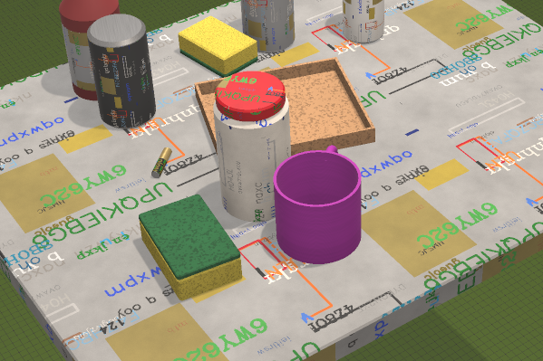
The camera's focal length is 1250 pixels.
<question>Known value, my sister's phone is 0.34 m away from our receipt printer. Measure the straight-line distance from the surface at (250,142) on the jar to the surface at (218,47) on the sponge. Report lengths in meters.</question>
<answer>0.31 m</answer>
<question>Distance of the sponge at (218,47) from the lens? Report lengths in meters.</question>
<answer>1.53 m</answer>
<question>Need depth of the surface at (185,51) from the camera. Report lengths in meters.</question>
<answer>1.57 m</answer>
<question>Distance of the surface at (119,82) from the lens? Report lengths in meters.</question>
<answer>1.42 m</answer>
